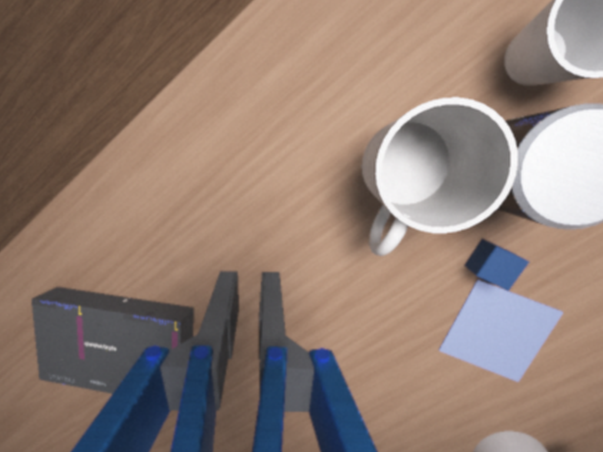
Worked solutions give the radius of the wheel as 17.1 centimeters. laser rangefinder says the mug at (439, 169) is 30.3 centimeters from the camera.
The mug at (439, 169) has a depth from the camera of 30.3 centimeters.
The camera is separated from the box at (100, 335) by 33.5 centimeters.
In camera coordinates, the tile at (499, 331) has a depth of 33 centimeters.
